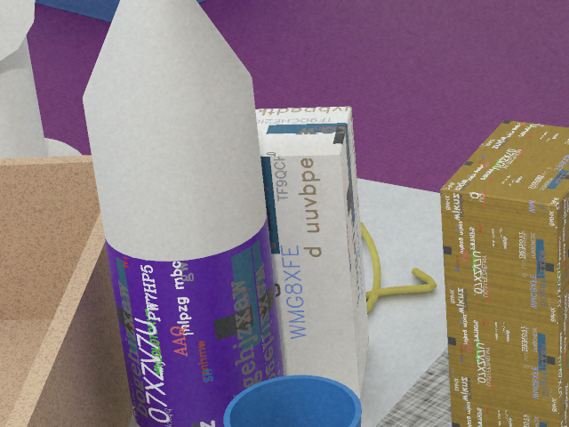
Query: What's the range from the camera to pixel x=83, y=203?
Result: about 101.4 cm
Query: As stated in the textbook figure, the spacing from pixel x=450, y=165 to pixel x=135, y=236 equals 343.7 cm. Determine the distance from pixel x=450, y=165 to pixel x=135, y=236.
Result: 343.7 cm
